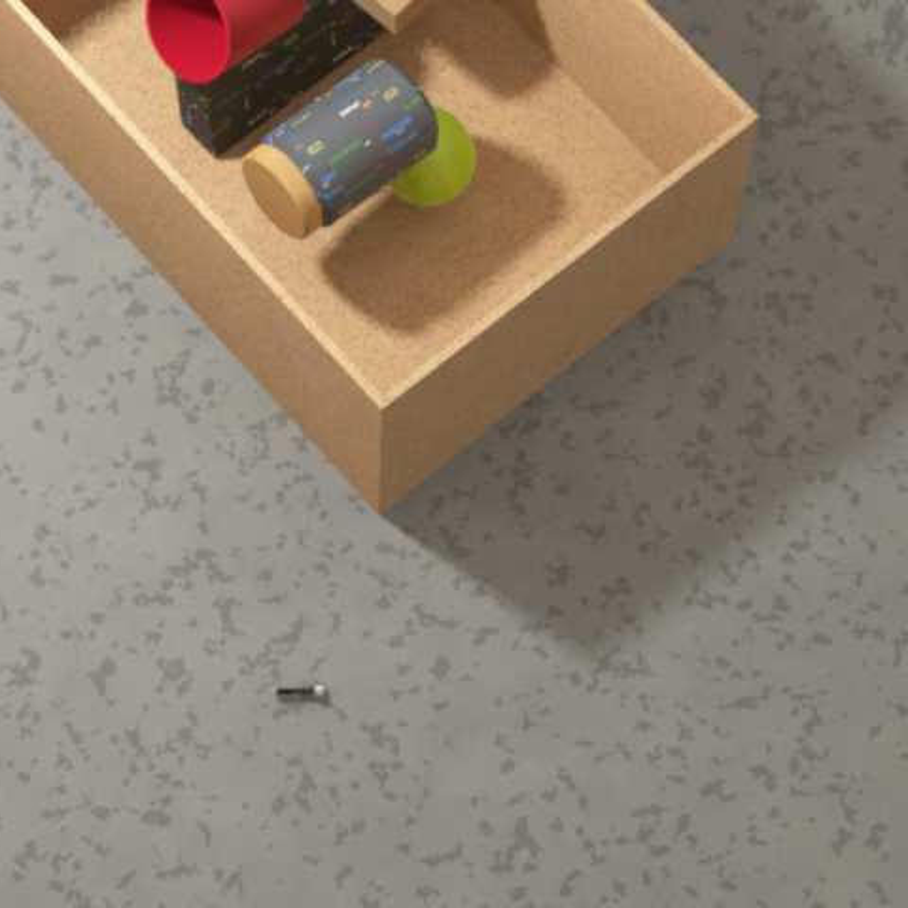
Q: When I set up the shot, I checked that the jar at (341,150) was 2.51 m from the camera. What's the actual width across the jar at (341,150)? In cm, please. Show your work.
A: Distance ≈ 251.0 cm (from the question)
Opposite edges: (309, 104), (372, 193)
Size in pixels = √((372 - 309)² + (193 - 104)²) = 109 px
Focal length ≈ 4060 px
True size = distance · size in pixels / focal length = 251.0 · 109 / 4060 = 6.7 cm
